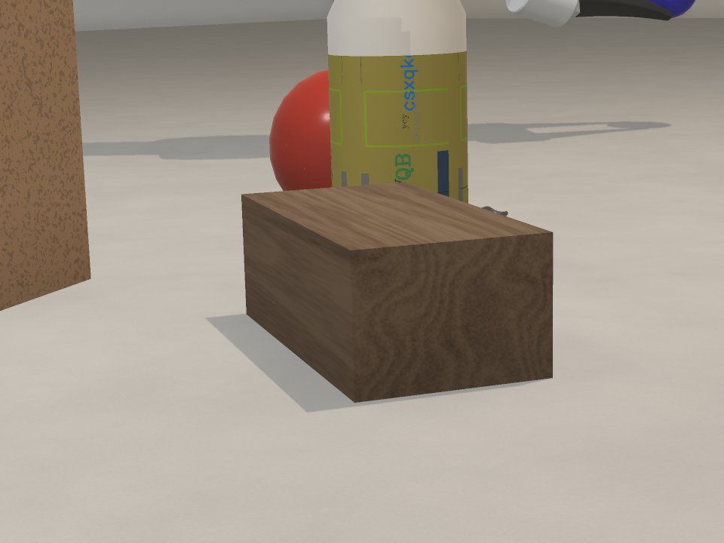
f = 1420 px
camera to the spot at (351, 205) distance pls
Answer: Along the camera's viewing axis, the spot at (351, 205) is 44 cm out.
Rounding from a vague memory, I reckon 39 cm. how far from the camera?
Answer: The spot at (351, 205) has a depth from the camera of 44 cm.
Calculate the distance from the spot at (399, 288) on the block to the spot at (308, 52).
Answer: As the crow flies, the spot at (399, 288) on the block to the spot at (308, 52) is 201 cm.
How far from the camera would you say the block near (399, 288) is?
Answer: Relative to the camera, the block near (399, 288) sits at a depth of 38 cm.
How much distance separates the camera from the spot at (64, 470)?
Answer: The spot at (64, 470) is at a depth of 33 cm.
